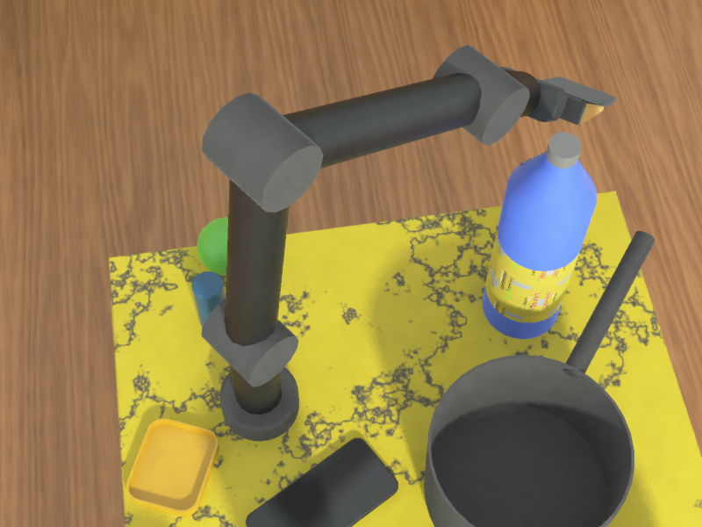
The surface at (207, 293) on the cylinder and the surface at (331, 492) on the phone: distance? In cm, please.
24.7 centimeters
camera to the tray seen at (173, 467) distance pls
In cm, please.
122.7 centimeters
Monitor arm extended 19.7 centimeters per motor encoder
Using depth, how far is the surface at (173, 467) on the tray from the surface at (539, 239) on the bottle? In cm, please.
45.4 centimeters
